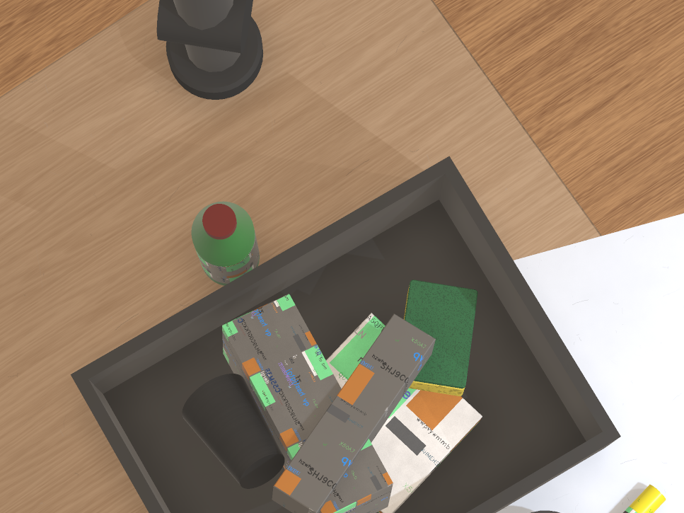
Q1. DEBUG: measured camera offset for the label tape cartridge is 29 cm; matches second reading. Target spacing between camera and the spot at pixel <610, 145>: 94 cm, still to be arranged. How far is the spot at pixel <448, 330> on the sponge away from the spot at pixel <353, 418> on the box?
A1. around 14 cm

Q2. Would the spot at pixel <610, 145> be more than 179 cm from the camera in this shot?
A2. yes

